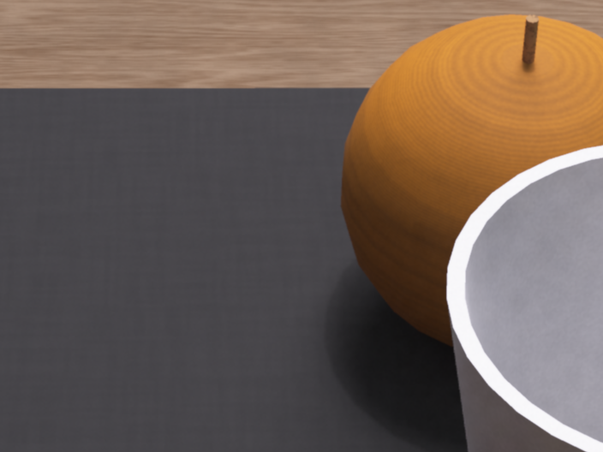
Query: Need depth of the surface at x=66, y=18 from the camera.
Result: 75.7 in
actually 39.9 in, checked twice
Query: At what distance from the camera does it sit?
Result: 39.9 in
